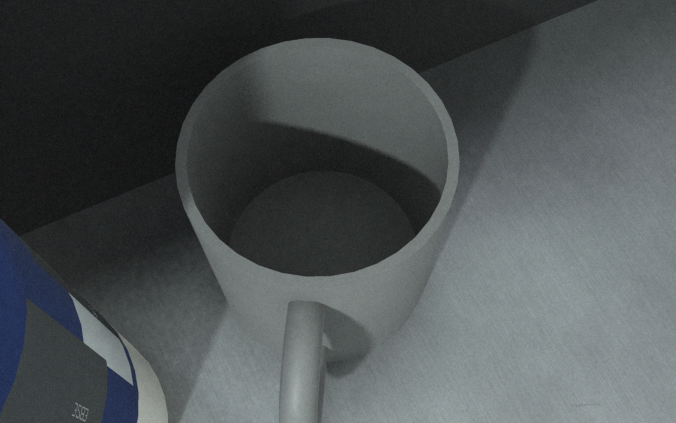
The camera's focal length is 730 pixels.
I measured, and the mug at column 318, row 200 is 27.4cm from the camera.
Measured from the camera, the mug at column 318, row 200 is 27.4cm away.
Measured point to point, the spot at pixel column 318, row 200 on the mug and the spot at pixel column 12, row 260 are 15cm apart.
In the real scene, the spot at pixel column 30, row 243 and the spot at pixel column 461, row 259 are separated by 16cm, point to point.
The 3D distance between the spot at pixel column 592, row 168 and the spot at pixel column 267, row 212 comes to 12.8cm.
